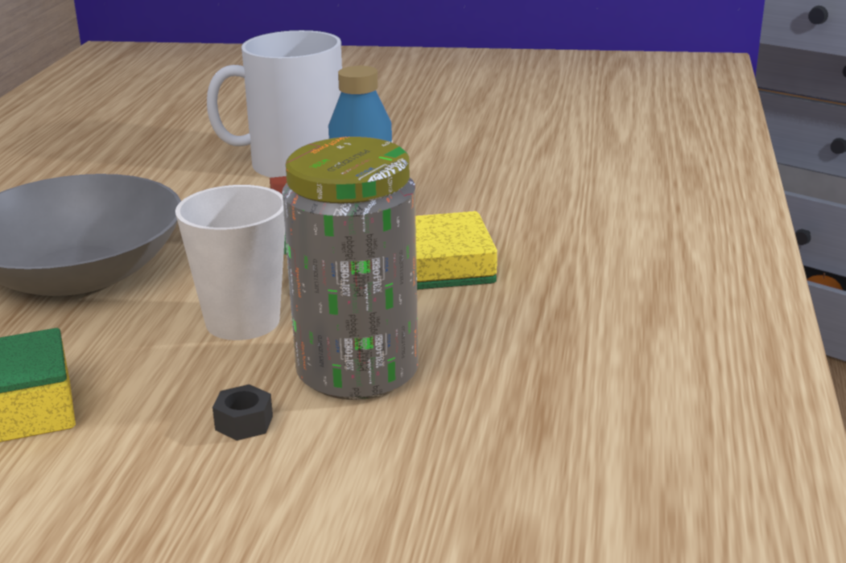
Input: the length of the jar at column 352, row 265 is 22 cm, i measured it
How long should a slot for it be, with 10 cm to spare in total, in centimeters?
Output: That comes to 32 cm.
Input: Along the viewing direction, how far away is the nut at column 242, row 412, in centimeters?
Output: 91.7 cm from the camera.
